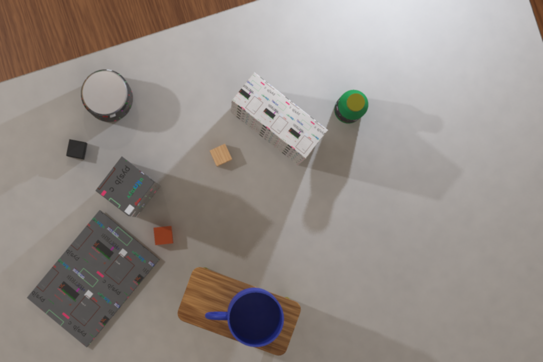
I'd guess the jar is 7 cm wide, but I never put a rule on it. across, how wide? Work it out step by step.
Depth ~ 234.7 cm
Endpoints: (88, 76), (126, 114)
Apparent span = sqrt((126 - 88)**2 + (114 - 76)**2) = 54 px
Focal length ~ 1350 px
Physical span = depth * apparent span / focal length = 234.7 * 54 / 1350 = 9.4 cm
